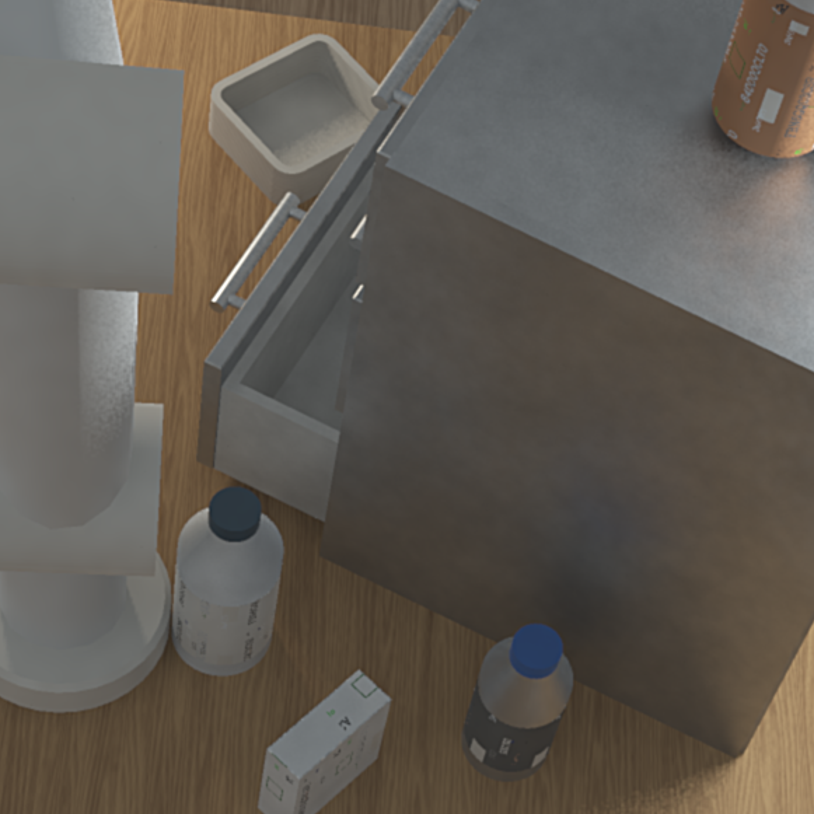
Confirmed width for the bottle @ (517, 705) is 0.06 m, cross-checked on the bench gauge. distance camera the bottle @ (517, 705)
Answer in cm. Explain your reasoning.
Actual size = 6.0 cm (as stated)
Opposite edges: (475, 686), (561, 717)
Size in pixels = √((561 - 475)² + (717 - 686)²) = 91 px
Focal length ≈ 2480 px
Depth = focal length × actual size / size in pixels = 2480 × 6.0 / 91 = 163.5 cm
